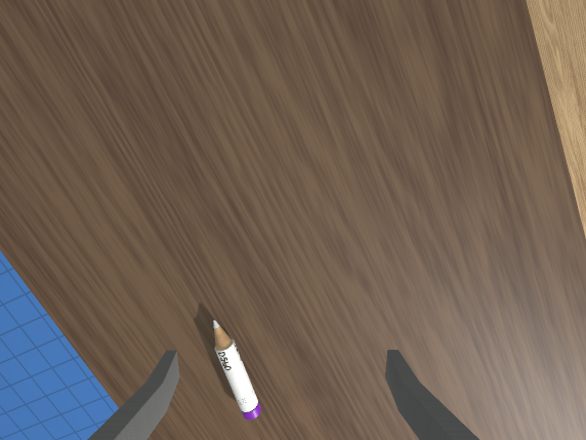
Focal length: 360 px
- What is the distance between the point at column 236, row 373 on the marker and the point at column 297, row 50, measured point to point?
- 22.3 centimetres
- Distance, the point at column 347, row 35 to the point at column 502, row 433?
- 32.7 centimetres
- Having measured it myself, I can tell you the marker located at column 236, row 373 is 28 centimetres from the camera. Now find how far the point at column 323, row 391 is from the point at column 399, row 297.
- 10.3 centimetres
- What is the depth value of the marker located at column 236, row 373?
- 28 centimetres
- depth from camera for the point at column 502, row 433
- 32.1 centimetres
